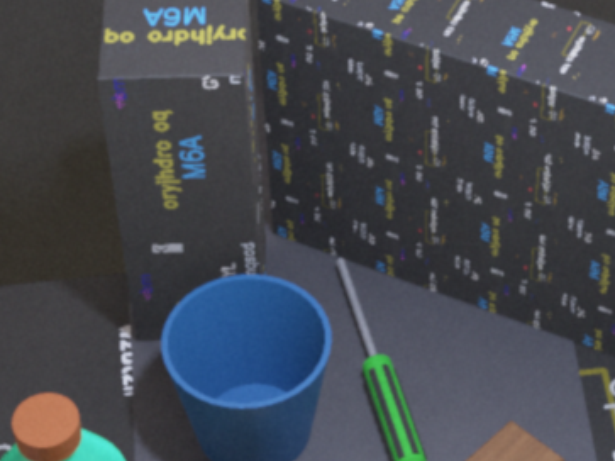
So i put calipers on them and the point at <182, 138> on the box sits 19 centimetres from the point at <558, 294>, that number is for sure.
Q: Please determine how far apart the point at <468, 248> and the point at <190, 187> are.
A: 13.6 centimetres
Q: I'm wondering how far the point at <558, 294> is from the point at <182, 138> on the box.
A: 19 centimetres
